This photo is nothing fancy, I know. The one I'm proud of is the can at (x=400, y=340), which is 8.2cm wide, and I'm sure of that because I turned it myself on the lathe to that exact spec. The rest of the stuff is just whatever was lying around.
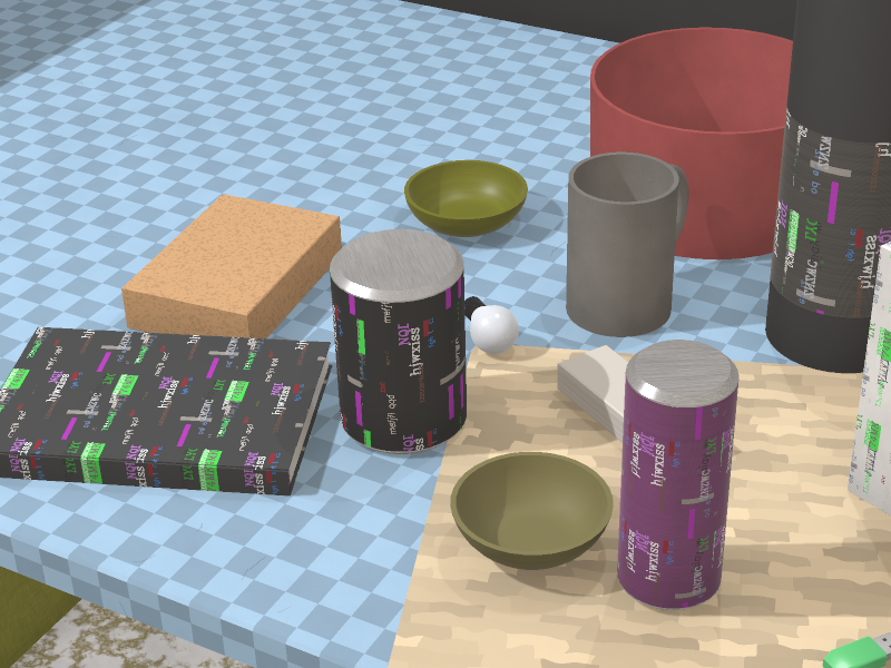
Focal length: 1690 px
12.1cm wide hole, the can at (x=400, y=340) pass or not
yes
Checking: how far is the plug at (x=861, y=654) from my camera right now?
roughly 92.8cm
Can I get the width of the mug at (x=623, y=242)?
roughly 7.5cm
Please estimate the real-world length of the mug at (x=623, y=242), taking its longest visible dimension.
roughly 13.2cm
